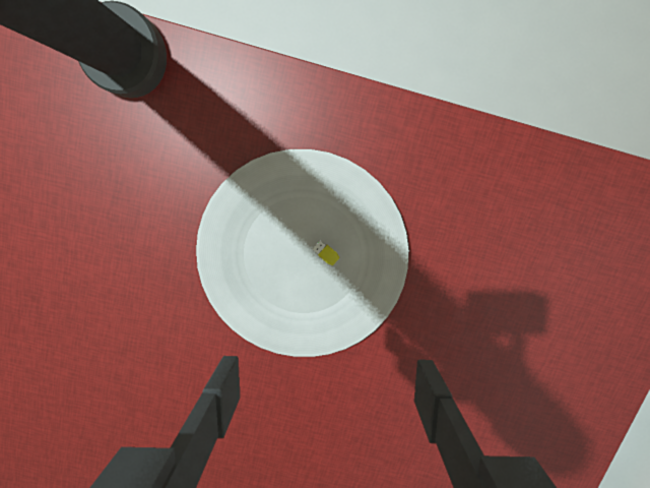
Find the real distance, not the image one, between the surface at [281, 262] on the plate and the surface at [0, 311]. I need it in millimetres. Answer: 378 millimetres.
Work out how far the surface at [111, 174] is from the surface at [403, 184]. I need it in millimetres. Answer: 347 millimetres.
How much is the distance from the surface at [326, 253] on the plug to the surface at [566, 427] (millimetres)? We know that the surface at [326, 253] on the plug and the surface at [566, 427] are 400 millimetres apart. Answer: 400 millimetres.
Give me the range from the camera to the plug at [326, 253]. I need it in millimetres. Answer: 372 millimetres.
